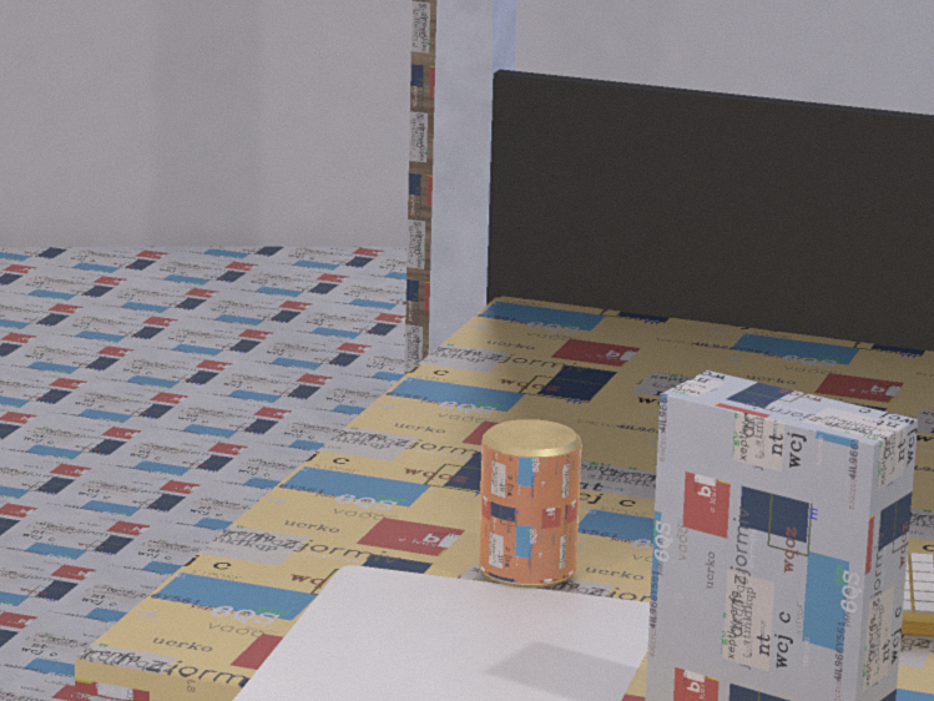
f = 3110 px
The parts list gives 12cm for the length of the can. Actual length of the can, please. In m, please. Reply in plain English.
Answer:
0.12 m.
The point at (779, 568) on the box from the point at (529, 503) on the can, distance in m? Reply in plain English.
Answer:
0.3 m
